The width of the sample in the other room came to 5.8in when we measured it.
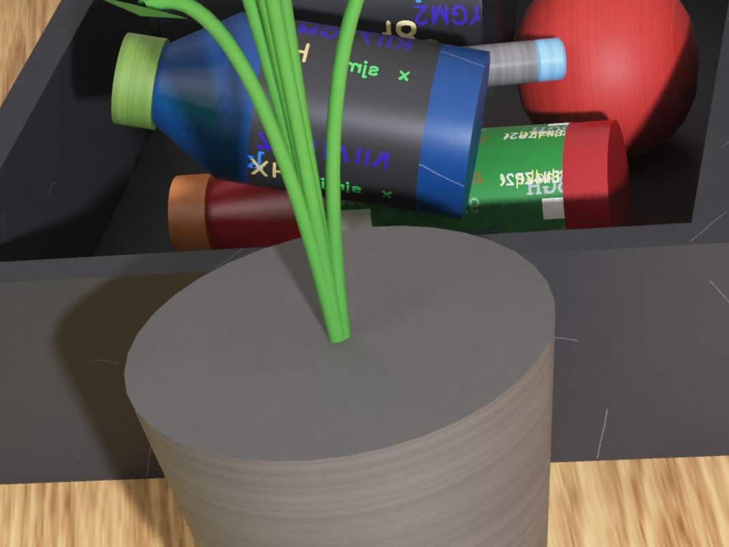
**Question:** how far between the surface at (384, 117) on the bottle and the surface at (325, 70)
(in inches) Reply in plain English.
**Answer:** About 1in apart.

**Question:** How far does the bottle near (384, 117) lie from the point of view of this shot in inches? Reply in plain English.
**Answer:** Depth: 38.8in.

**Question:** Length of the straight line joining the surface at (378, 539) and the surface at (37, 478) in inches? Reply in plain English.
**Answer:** I'd say 8.7in.

